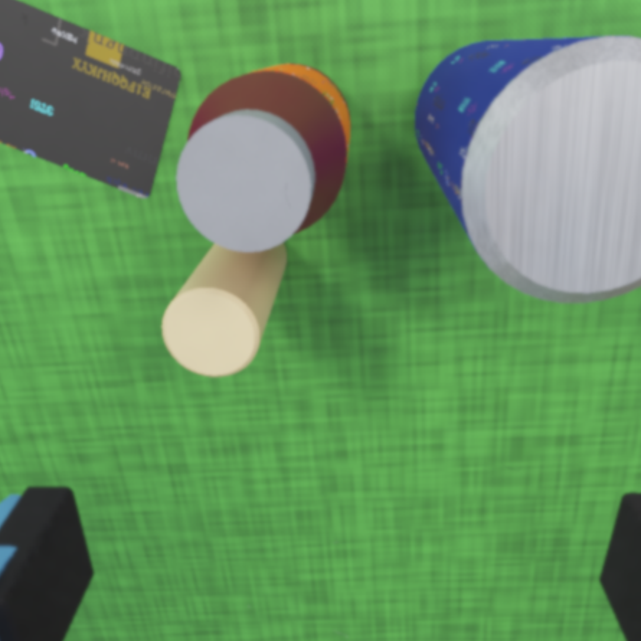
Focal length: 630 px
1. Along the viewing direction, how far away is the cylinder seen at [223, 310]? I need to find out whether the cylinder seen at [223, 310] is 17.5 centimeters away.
19.4 centimeters.
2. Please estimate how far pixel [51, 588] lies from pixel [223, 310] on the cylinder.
11.8 centimeters.
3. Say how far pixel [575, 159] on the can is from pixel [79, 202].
21.2 centimeters.
